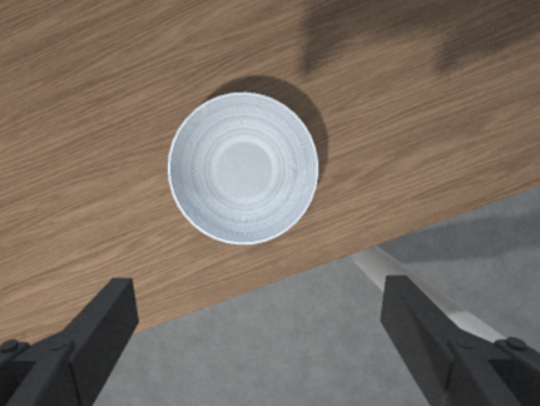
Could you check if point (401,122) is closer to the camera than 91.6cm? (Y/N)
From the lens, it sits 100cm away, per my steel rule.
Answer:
N.
